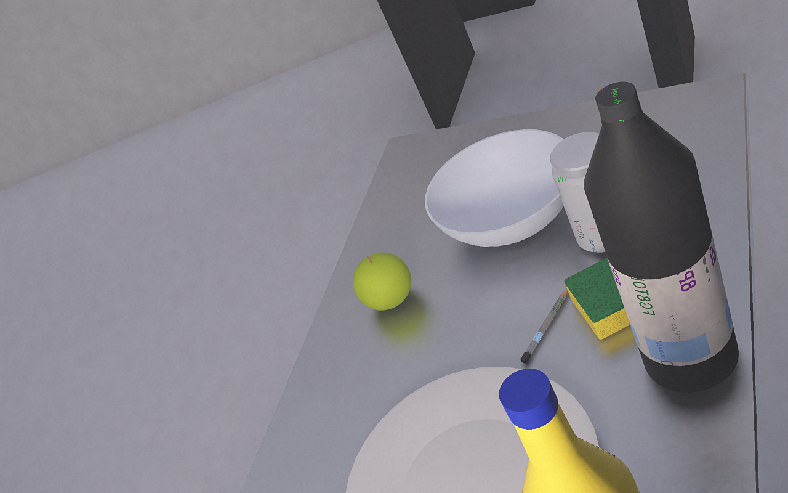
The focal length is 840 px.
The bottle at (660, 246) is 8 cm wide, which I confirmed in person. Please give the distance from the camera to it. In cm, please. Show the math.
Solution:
True size ≈ 8.0 cm (as stated)
Opposite edges: (605, 249), (709, 224)
Apparent size = √((709 − 605)² + (249 − 224)²) = 107 px
Distance = focal length × true size / apparent size = 840 × 8.0 / 107 = 62.8 cm
